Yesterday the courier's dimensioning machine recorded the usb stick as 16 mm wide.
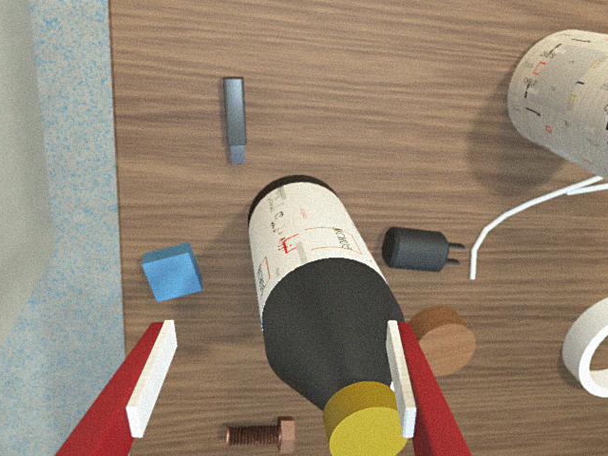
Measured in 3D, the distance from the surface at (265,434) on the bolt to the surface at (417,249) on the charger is 196 mm.
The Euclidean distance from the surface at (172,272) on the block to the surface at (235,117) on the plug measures 109 mm.
